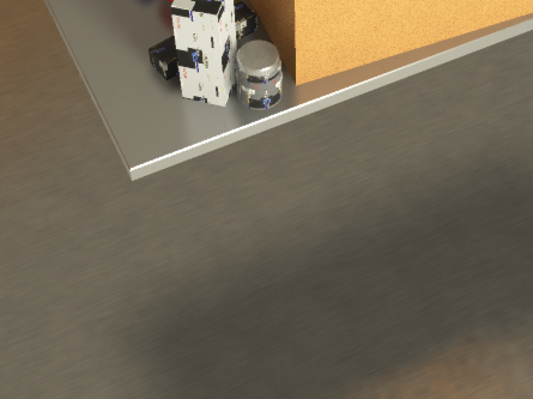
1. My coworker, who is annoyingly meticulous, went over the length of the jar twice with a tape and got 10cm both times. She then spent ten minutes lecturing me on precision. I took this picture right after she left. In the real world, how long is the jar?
10cm end to end.
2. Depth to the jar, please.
It's 160cm away.
